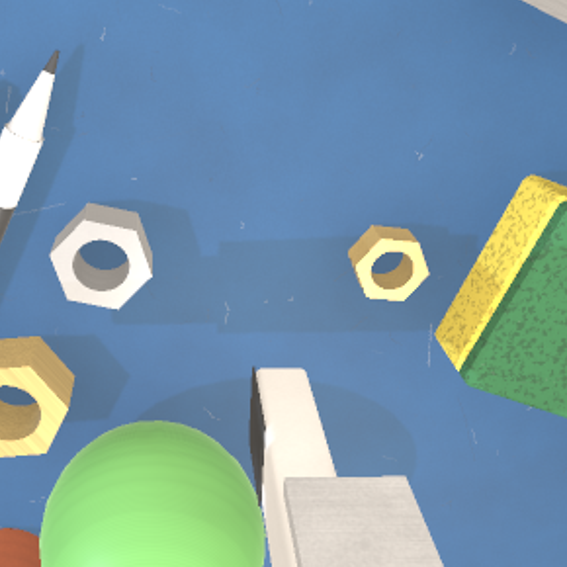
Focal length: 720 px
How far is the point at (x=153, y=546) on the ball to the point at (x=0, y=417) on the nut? 2.8 inches
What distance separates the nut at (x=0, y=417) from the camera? 8.9 inches
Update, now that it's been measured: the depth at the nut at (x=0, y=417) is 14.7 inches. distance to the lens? 14.7 inches
